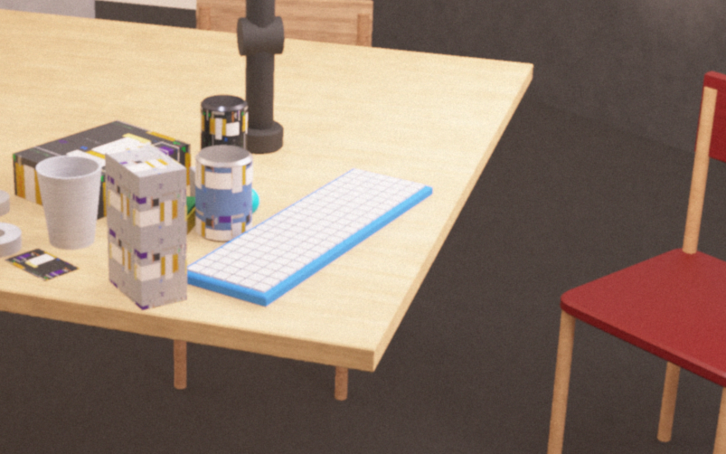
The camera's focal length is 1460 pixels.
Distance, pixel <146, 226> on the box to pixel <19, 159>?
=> About 0.4 metres
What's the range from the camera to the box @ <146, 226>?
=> About 1.66 metres
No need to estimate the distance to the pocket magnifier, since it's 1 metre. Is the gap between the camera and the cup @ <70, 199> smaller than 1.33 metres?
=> No
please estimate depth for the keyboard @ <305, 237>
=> About 1.87 metres
